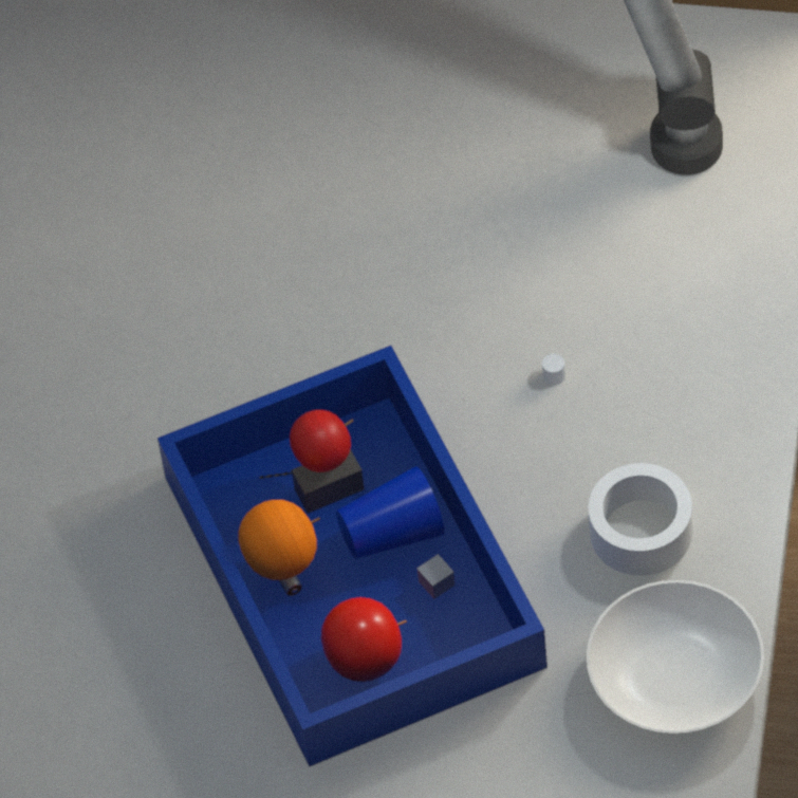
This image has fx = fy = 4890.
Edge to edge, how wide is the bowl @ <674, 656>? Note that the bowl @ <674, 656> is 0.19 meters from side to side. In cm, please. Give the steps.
Actual span ≈ 19.0 cm (from the question)
Answer: 19.0 cm
